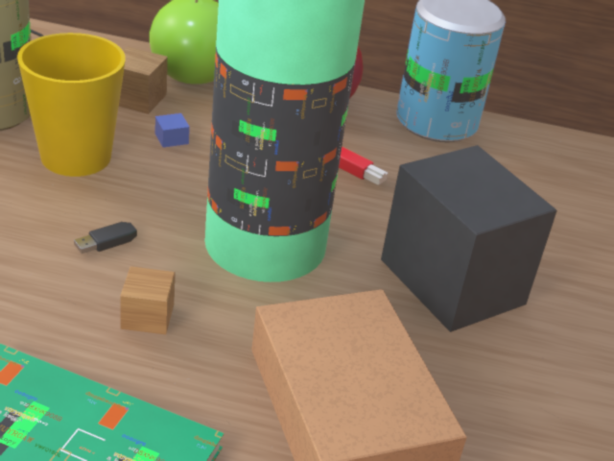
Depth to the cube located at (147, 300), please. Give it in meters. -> I'd estimate 0.603 m.
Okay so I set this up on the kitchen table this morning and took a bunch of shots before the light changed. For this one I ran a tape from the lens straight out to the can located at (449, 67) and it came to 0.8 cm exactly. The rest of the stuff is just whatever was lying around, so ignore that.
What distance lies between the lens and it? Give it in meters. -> 0.8 cm can't be right. It looks like about 0.797 m.
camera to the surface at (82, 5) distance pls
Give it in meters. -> Roughly 1.197 m.
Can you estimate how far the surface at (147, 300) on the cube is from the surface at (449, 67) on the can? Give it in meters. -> 0.34 m or so.
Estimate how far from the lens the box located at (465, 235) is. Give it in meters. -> Around 0.61 m.
